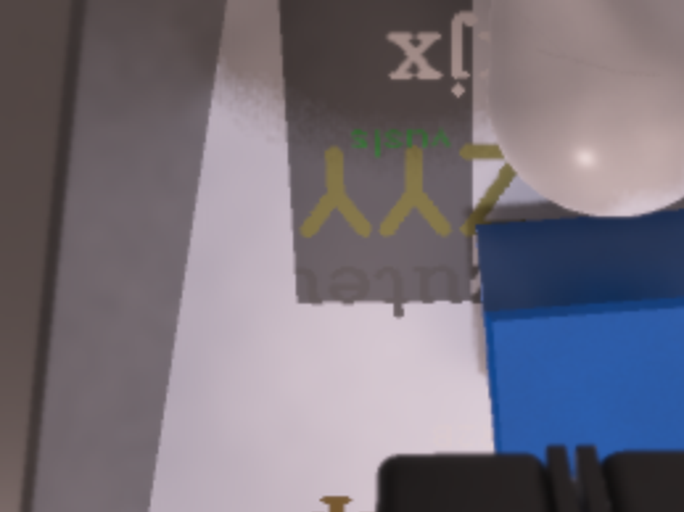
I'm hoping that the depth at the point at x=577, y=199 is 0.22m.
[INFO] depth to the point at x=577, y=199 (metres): 0.162
